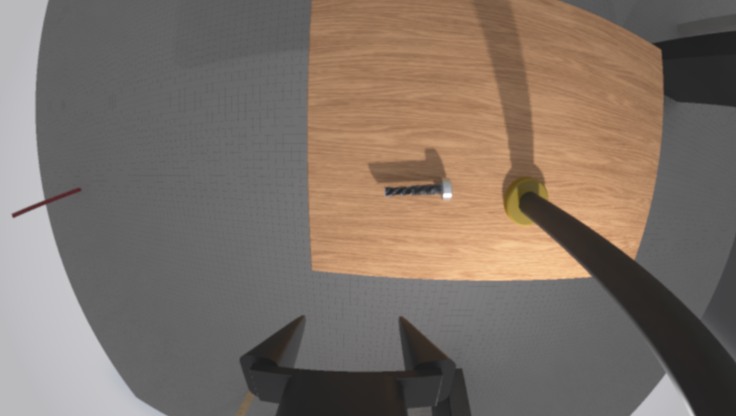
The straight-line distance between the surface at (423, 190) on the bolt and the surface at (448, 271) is 18.2 centimeters.
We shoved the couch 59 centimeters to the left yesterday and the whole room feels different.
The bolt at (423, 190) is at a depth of 44.6 centimeters.
